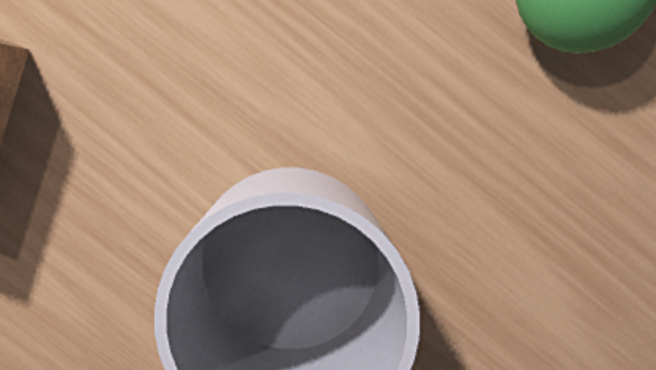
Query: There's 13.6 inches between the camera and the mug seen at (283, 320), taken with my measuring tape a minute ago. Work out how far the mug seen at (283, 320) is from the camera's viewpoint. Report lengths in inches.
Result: 13.6
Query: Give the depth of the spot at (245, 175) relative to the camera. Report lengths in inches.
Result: 13.5
